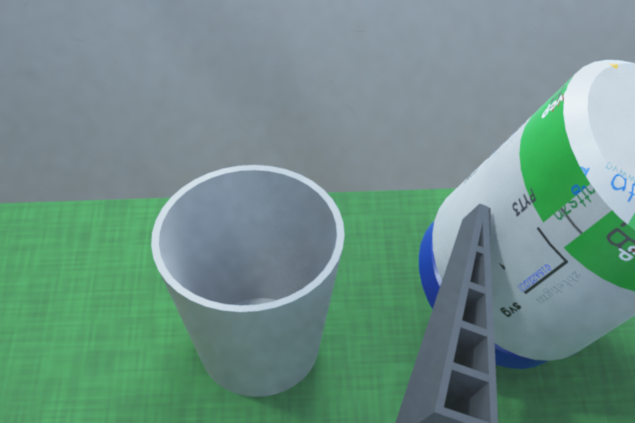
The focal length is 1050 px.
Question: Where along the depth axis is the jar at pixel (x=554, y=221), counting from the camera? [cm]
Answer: 38.6

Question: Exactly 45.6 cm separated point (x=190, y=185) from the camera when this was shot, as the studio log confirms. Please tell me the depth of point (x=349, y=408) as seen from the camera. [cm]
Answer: 47.4

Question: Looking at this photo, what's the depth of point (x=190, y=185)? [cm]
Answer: 45.6

